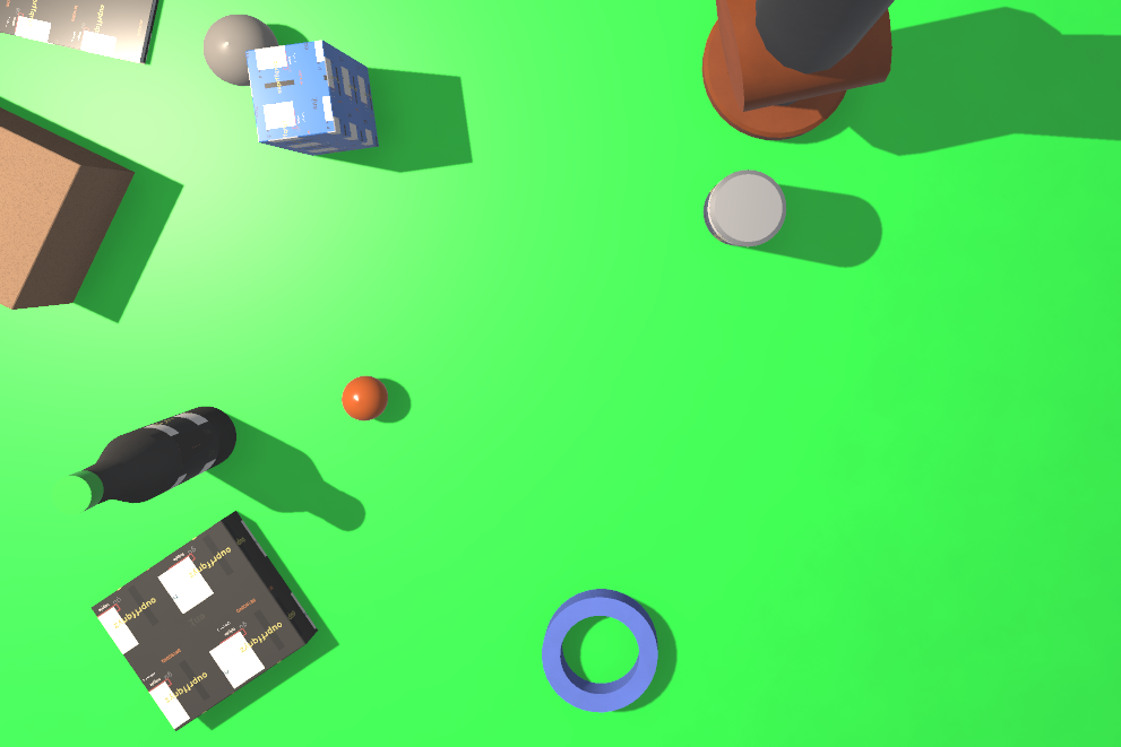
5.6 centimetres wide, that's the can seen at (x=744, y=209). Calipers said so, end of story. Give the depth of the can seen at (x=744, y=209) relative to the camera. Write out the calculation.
Physical span = 5.6 cm (as stated)
Endpoints: (704, 207), (785, 207)
Span in the image = 785 − 704 = 81 px
Focal length ≈ 1020 px
Depth = focal length × physical span / span in the image = 1020 × 5.6 / 81 = 70.5 cm
